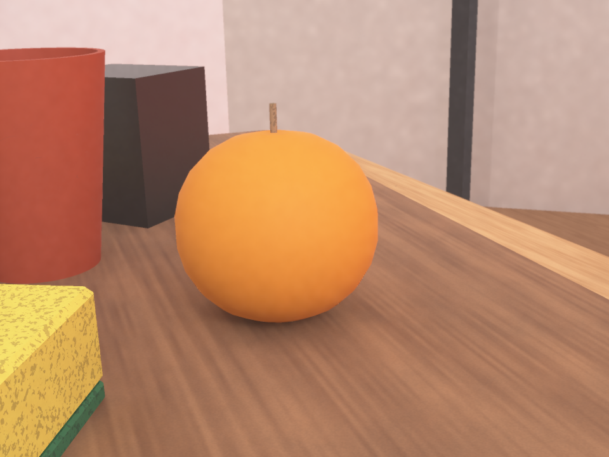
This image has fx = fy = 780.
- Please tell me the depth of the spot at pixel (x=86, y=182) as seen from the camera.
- 328 mm.
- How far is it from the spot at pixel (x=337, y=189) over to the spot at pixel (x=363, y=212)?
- 14 mm.
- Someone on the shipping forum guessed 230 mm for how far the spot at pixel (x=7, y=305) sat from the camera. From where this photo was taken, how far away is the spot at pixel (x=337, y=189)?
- 256 mm.
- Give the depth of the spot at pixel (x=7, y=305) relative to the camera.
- 211 mm.
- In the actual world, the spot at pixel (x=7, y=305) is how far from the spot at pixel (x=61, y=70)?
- 124 mm.
